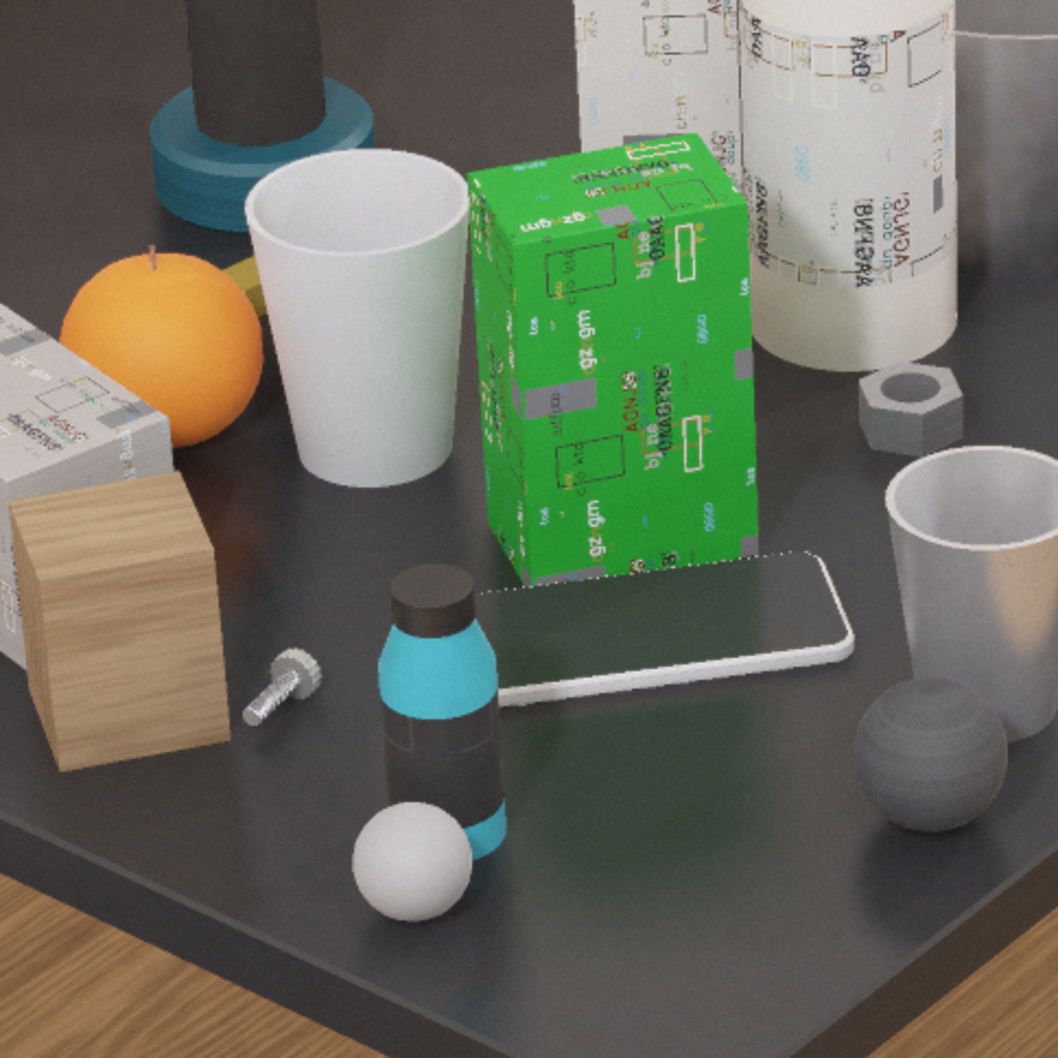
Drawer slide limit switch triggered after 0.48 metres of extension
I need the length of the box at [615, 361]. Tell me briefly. Maybe 0.17 metres.
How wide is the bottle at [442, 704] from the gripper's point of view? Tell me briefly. That'd be about 0.04 metres.
